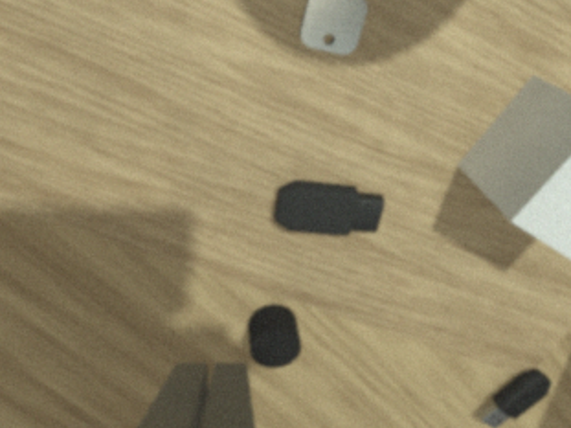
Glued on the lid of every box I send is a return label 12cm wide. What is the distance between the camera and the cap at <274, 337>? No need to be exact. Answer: 23cm
